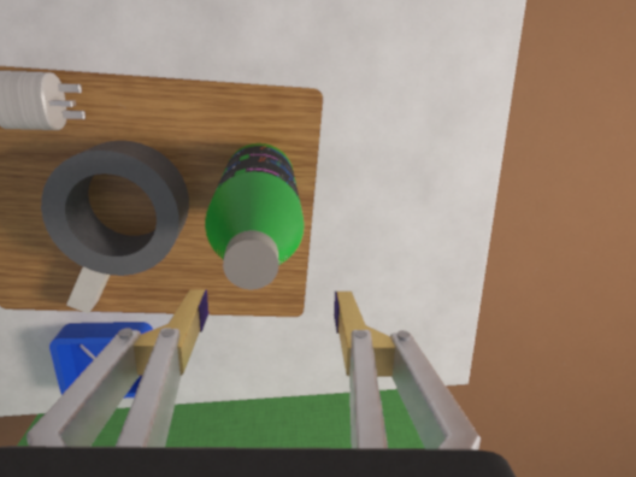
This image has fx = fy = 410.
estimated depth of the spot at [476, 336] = 1289 mm
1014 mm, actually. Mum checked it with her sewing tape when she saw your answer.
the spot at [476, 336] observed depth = 1014 mm
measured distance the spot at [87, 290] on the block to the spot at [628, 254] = 1097 mm
